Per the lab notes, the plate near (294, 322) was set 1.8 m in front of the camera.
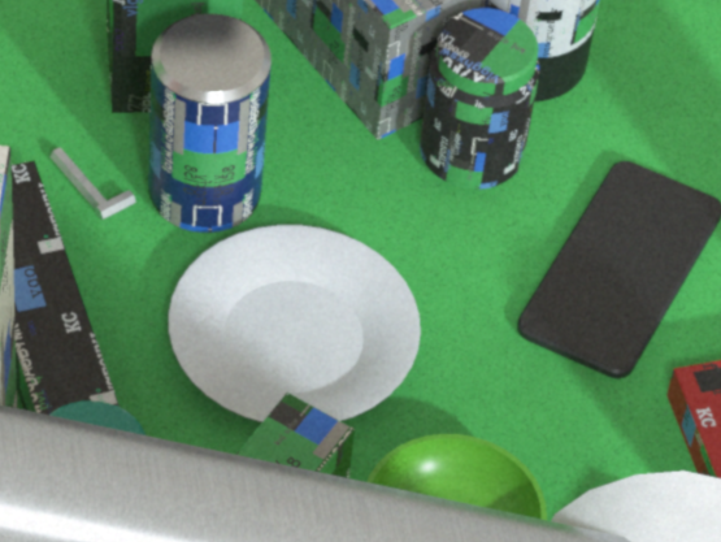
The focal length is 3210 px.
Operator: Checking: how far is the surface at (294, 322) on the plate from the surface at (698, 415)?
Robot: 0.23 m
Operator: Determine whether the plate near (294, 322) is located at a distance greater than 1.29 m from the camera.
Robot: yes
